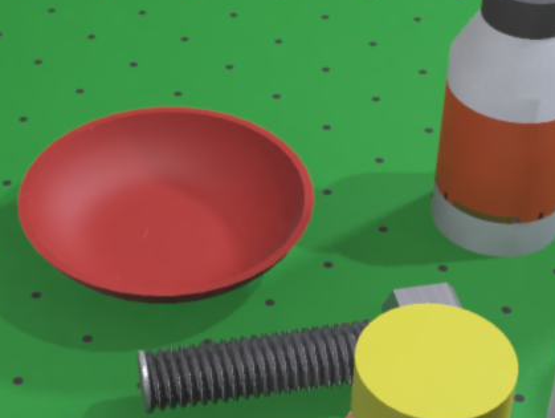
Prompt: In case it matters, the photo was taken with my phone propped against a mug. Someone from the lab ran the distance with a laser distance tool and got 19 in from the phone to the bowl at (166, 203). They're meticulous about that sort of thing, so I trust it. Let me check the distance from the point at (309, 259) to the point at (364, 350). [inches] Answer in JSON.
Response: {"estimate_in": 8.5}

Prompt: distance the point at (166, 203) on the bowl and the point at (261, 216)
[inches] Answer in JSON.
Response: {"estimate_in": 1.3}

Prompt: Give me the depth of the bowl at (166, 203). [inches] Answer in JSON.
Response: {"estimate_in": 19}

